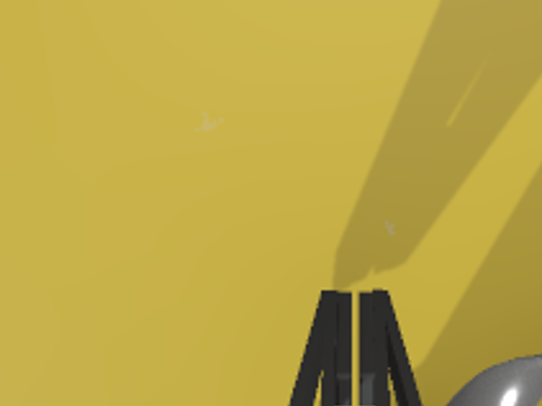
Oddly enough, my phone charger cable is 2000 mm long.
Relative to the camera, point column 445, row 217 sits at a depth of 128 mm.
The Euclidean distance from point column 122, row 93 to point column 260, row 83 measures 21 mm.
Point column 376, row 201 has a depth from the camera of 125 mm.
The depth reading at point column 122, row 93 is 111 mm.
